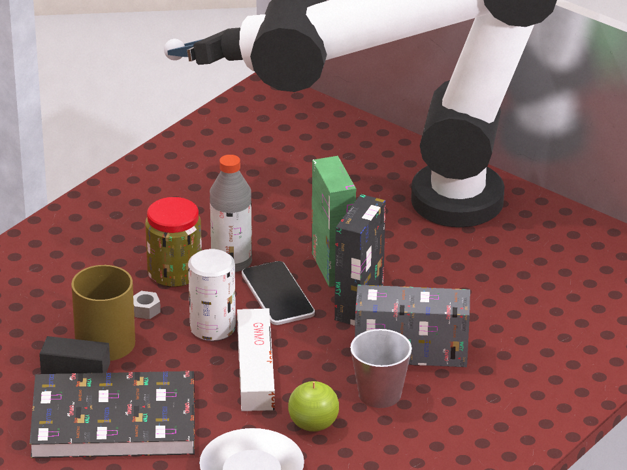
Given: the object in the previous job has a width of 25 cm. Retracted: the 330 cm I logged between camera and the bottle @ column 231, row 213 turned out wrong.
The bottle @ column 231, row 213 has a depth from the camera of 367 cm.
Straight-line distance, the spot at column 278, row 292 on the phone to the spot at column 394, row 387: 31 cm.
